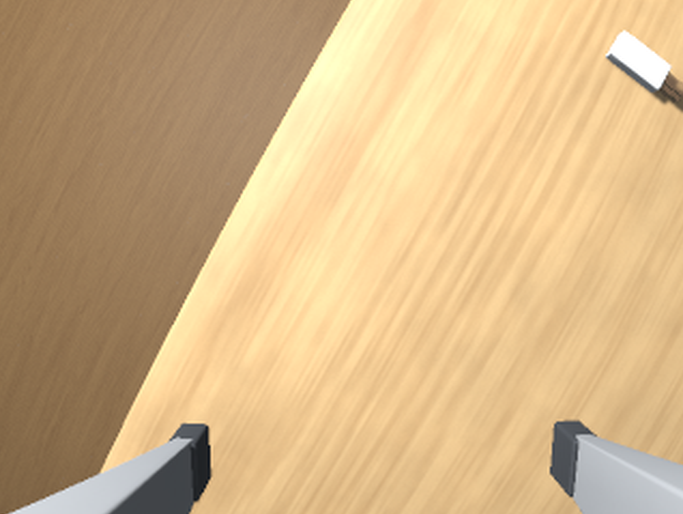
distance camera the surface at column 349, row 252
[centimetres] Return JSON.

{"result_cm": 36.7}

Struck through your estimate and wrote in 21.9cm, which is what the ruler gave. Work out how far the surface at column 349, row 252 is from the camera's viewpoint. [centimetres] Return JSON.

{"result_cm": 21.9}

